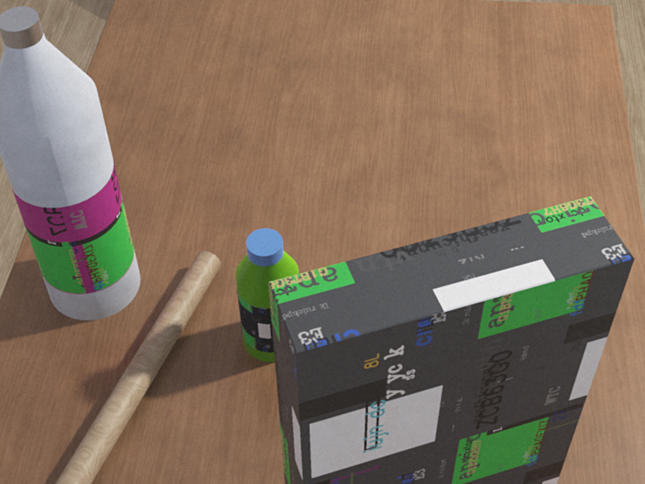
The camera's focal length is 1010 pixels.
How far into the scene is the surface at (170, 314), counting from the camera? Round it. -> 91 centimeters
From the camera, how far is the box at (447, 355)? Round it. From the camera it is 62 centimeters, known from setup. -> 62 centimeters
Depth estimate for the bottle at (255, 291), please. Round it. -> 83 centimeters
